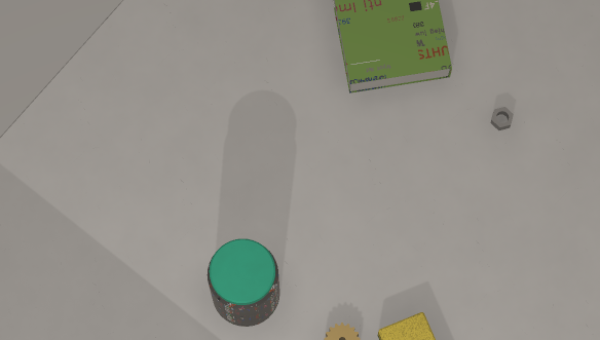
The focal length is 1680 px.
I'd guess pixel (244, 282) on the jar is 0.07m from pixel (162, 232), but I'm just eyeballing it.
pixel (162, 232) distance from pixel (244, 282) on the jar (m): 0.2
